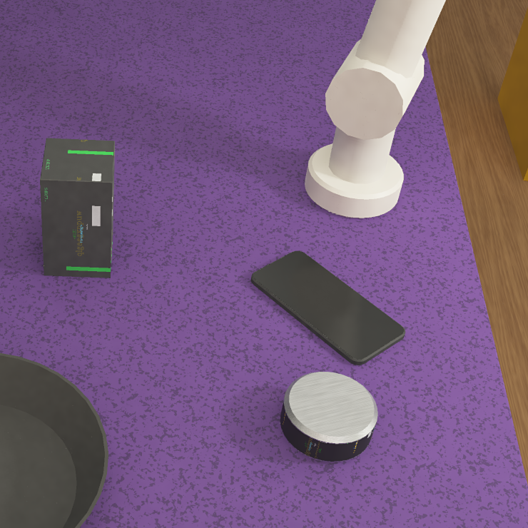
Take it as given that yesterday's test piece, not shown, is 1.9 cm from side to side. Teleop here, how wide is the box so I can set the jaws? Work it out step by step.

Depth ≈ 98.3 cm
Endpoints: (41, 207), (113, 208)
Apparent span = √((113 − 41)² + (208 − 207)²) = 72 px
Focal length ≈ 980 px
True span = depth × apparent span ÷ focal length = 98.3 × 72 ÷ 980 = 7.2 cm
